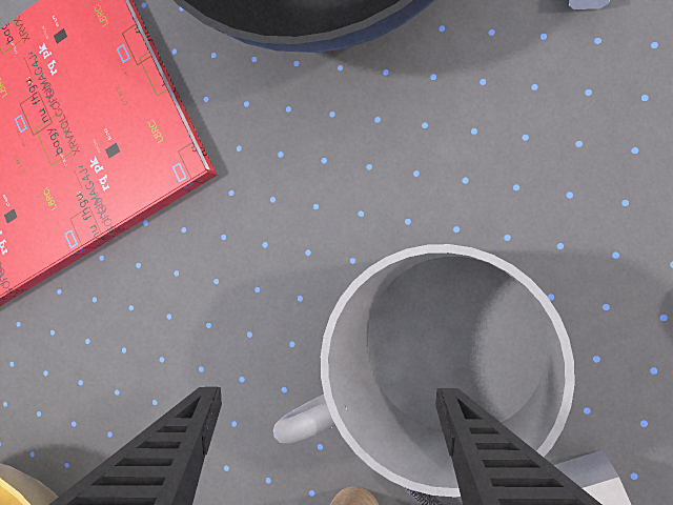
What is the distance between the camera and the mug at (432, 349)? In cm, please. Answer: 28.3
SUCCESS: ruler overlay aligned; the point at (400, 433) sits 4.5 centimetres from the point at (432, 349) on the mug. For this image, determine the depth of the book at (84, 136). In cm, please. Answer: 32.2
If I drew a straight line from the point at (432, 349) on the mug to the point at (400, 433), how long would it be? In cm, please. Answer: 4.5
